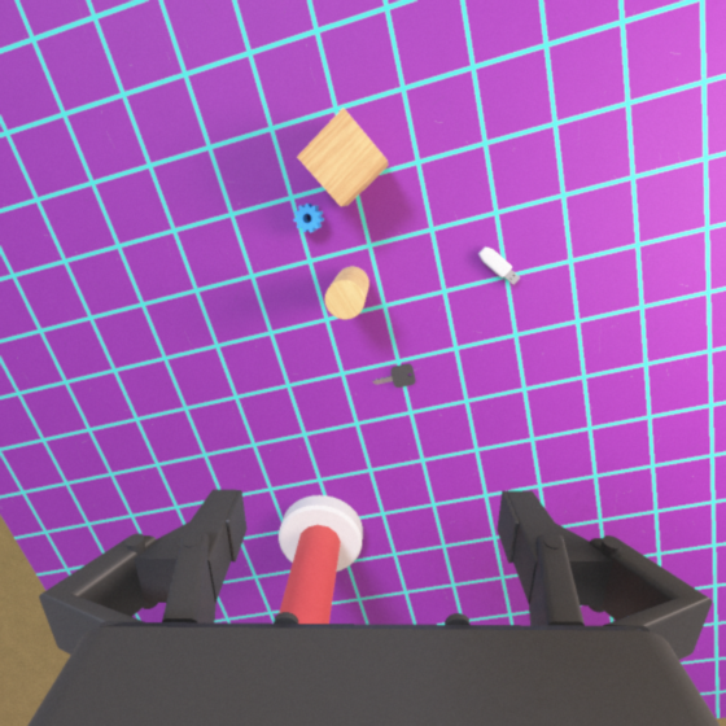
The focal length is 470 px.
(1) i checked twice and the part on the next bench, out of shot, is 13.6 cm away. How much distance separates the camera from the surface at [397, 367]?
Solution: Its depth is about 45 cm.
